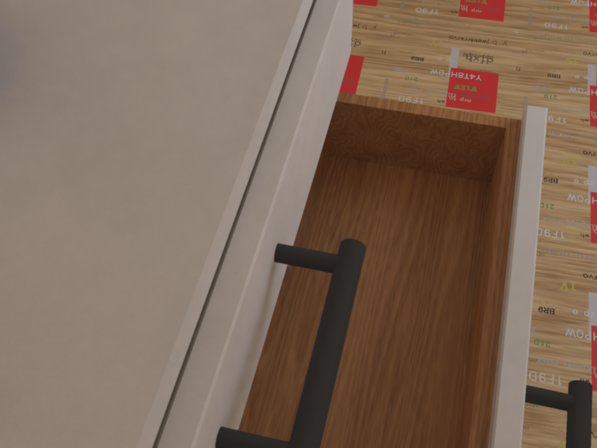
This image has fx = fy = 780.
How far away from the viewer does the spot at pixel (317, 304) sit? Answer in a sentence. Its depth is about 16.9 inches.
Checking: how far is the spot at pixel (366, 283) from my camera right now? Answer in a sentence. Its depth is about 17.2 inches.
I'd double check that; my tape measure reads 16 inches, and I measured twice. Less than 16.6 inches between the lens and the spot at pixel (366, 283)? Yep.
